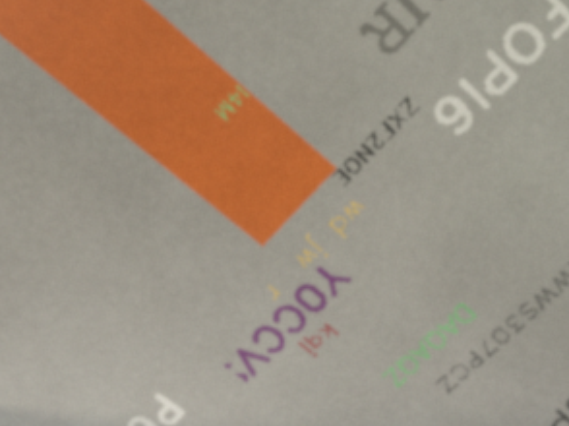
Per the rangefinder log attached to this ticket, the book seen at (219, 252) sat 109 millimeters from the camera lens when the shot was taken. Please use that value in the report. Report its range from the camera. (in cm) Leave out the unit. 10.9
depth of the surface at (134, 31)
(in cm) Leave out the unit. 9.7
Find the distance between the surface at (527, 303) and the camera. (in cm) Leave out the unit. 11.7
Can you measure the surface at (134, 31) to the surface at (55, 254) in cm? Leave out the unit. 3.3
